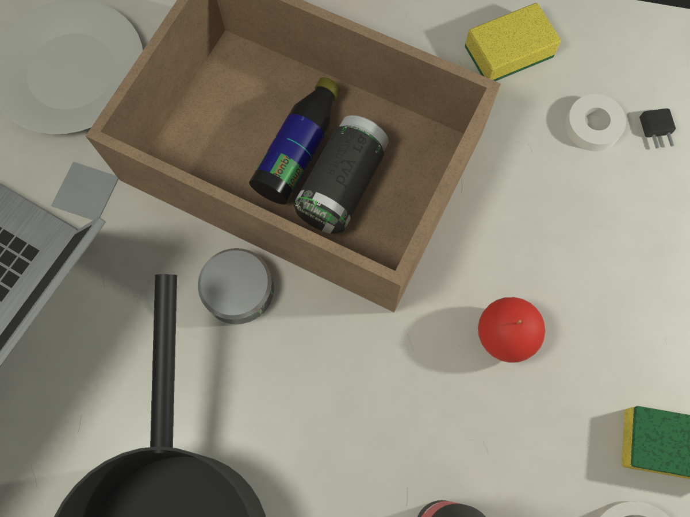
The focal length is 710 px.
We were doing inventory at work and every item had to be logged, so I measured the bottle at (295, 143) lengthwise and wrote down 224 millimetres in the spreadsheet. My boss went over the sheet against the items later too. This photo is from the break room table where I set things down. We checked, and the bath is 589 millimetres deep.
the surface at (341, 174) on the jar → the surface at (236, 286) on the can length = 233 millimetres
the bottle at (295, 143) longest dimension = 224 millimetres
